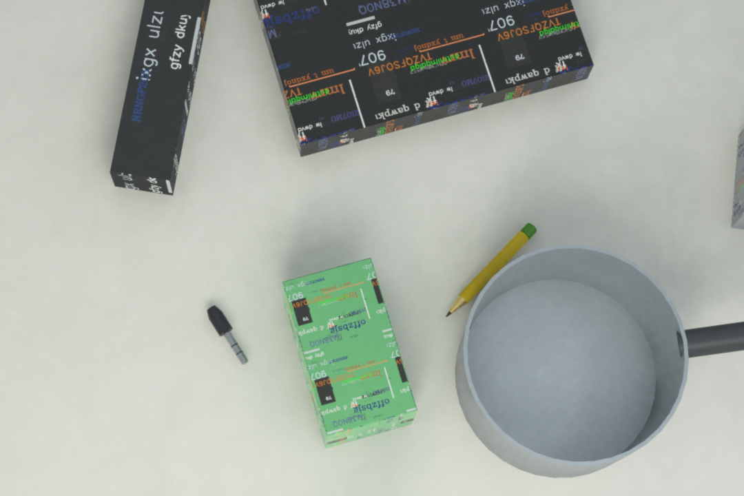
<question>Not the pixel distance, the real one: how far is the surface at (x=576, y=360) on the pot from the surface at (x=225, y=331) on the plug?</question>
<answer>0.28 m</answer>
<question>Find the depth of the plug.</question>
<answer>1.34 m</answer>
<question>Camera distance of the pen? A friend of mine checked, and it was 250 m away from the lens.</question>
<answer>I think there's been a mix-up: it looks like 1.35 m, not 250 m.</answer>
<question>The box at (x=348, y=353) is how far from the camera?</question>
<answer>1.27 m</answer>
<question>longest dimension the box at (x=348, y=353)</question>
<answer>0.13 m</answer>
